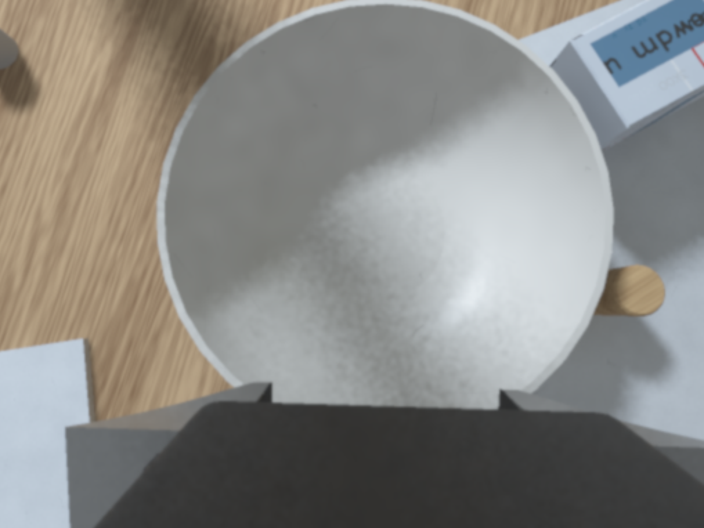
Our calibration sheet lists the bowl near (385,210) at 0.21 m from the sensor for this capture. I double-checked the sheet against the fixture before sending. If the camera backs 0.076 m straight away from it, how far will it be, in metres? 0.286 m
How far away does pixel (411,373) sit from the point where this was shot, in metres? 0.183 m
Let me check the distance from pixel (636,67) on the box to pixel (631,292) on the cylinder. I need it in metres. 0.092 m
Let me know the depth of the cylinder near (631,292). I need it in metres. 0.172 m
